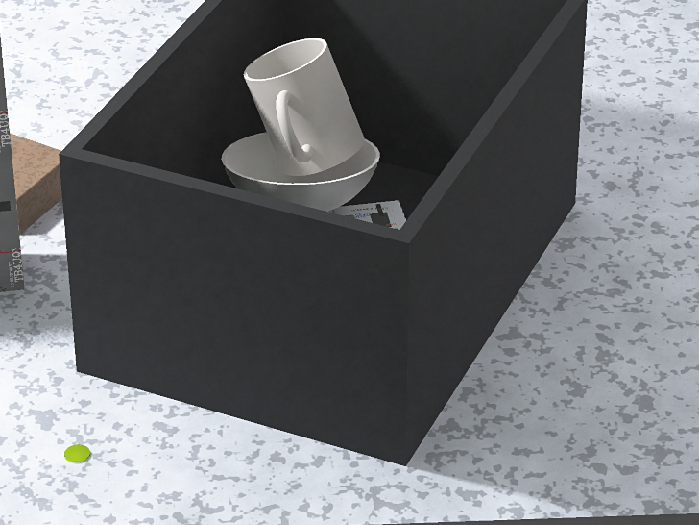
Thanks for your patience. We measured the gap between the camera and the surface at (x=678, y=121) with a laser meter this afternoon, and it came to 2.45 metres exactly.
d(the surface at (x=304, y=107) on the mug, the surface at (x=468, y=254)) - 0.21 metres
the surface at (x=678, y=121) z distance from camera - 2.45 metres
